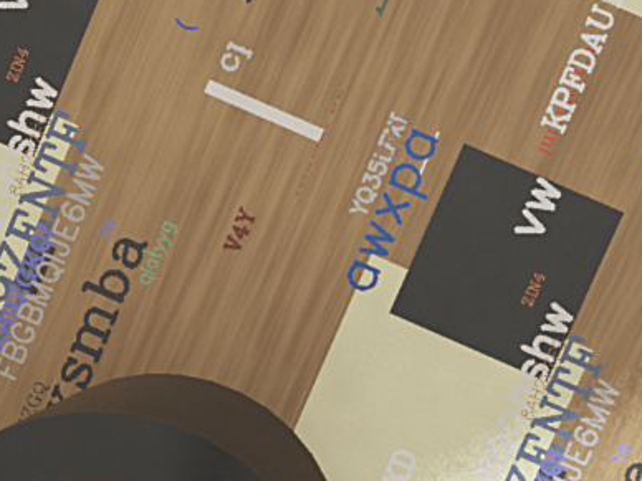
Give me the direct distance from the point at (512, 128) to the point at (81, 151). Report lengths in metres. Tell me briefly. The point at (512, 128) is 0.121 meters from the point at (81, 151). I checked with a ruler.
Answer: 0.121 meters, going by the figure you gave.
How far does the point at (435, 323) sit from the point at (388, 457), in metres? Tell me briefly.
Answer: 0.041 meters
